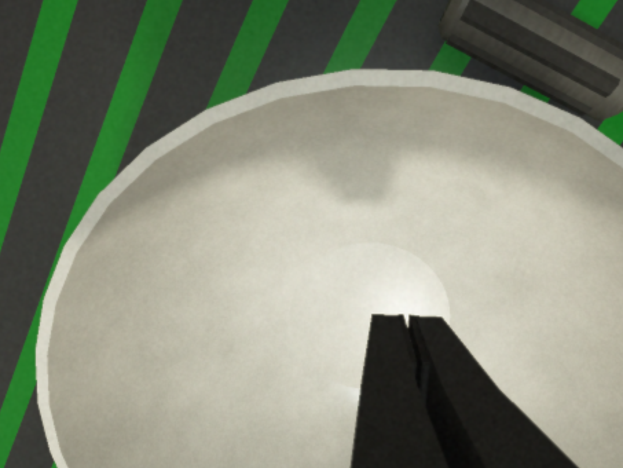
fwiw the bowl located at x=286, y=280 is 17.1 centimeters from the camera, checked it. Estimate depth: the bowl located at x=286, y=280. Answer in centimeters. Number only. 17.1
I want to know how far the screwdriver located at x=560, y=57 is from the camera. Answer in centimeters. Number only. 12.2
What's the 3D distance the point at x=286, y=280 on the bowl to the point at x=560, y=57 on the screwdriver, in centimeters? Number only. 13
